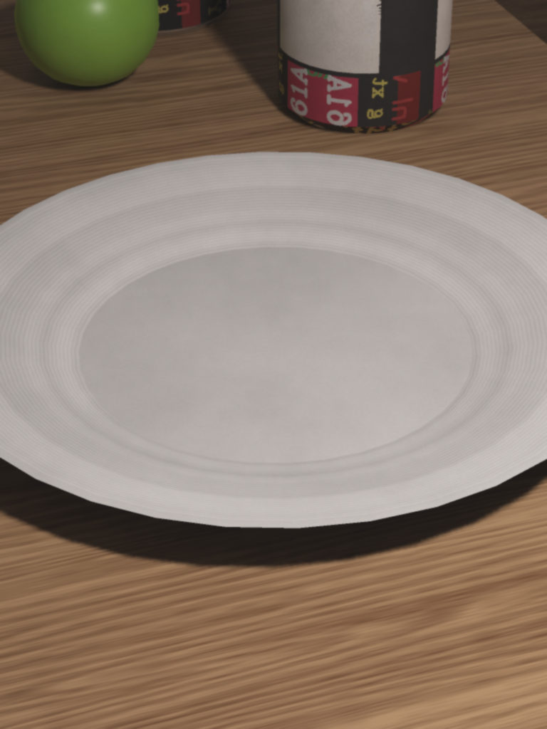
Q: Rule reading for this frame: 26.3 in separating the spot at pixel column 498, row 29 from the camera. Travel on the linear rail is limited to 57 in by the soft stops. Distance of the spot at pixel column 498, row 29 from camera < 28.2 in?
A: Yep
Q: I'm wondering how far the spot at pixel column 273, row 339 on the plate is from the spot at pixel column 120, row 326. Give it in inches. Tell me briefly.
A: I get 1.7 in.
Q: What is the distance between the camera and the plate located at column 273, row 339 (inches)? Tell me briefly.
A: 18.8 in from the camera.
